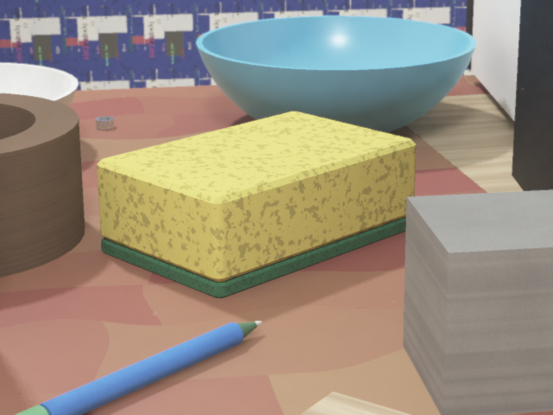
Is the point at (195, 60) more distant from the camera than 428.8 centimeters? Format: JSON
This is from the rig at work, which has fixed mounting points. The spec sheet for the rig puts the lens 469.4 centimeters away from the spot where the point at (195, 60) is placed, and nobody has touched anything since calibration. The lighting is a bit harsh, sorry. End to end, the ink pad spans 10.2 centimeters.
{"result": true}
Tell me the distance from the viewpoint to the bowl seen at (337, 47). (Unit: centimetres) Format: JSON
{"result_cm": 97.4}
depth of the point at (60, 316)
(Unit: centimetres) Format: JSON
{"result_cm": 59}
